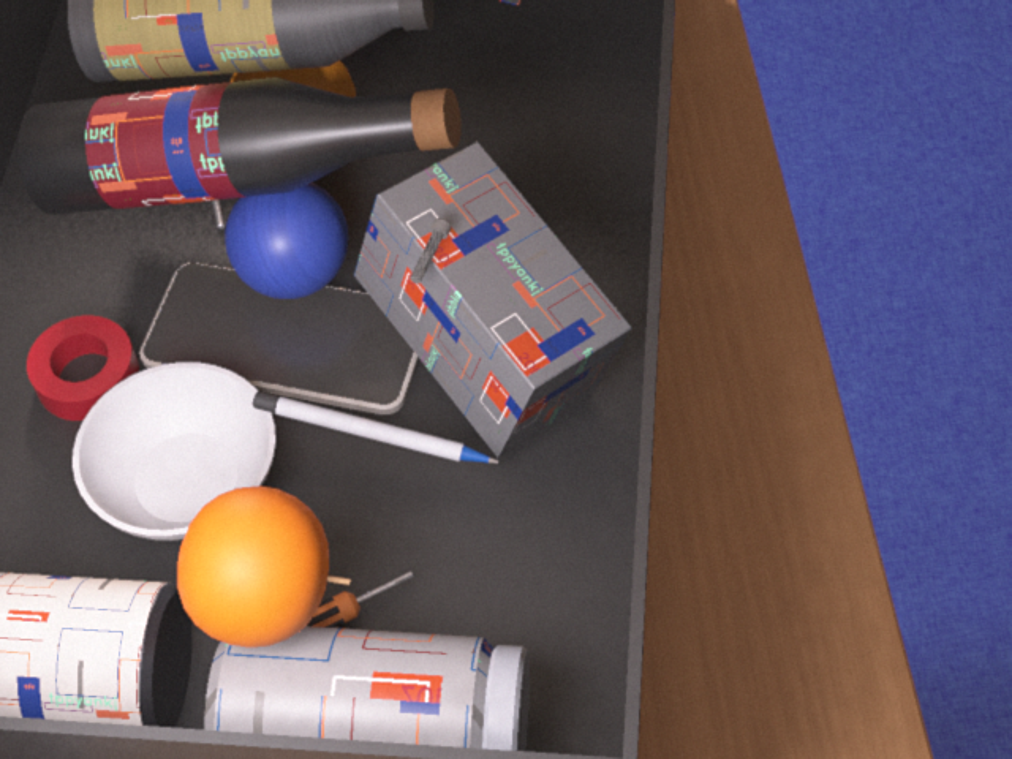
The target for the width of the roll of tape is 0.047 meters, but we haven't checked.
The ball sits 0.908 meters from the camera.
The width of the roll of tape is 0.056 meters.
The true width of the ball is 0.065 meters.
